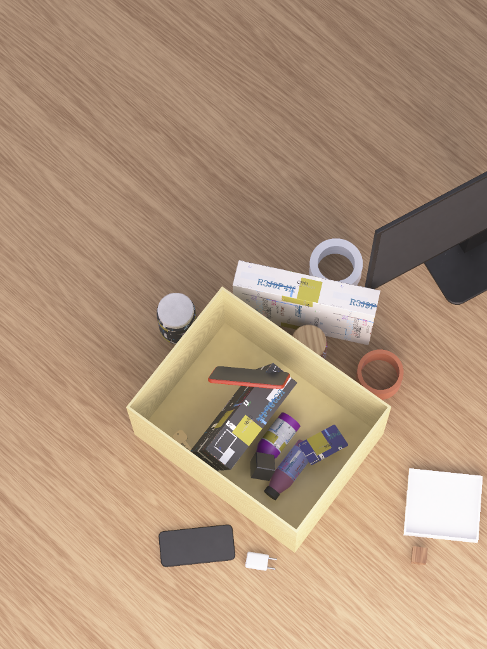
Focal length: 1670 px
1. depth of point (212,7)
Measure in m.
3.65 m
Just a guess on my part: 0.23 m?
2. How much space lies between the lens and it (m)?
3.65 m
